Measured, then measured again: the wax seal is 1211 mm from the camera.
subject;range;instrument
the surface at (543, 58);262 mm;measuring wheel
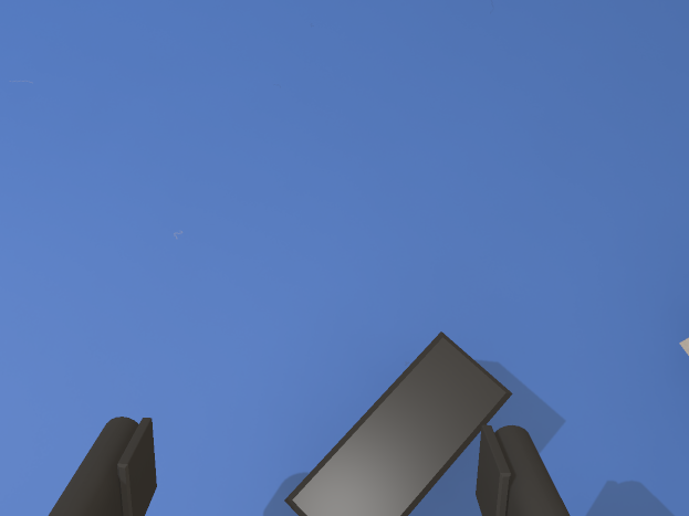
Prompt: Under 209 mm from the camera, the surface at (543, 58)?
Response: nope

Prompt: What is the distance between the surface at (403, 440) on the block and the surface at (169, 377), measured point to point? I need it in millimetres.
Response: 79 mm

